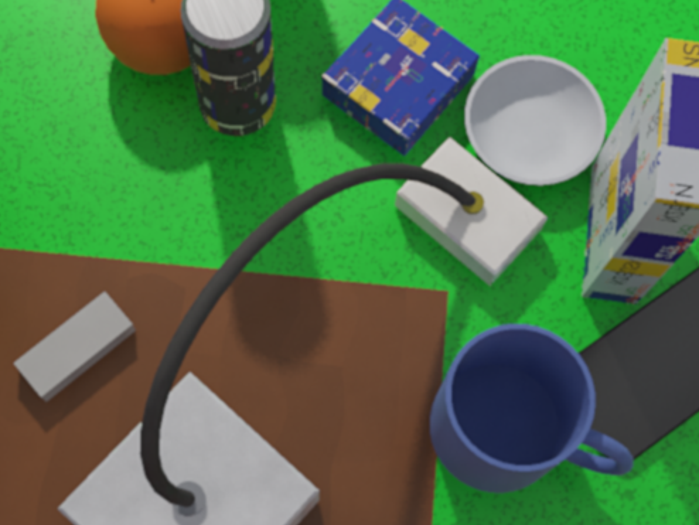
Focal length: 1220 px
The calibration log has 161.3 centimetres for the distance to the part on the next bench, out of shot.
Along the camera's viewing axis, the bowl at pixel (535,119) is 84.3 centimetres out.
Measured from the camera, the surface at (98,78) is 84.6 centimetres away.
